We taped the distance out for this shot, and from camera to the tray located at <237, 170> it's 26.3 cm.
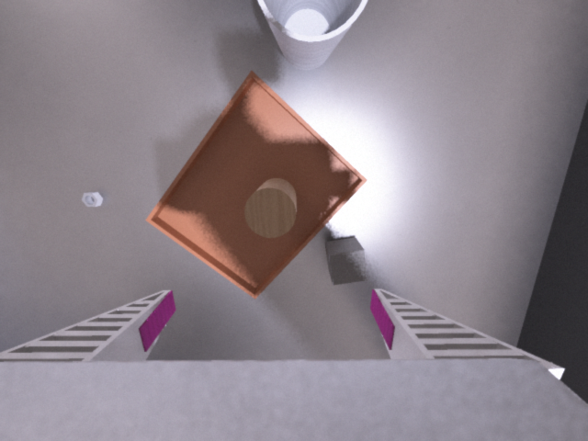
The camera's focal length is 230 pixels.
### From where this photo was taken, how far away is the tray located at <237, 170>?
26.3 cm

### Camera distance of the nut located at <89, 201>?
27.4 cm

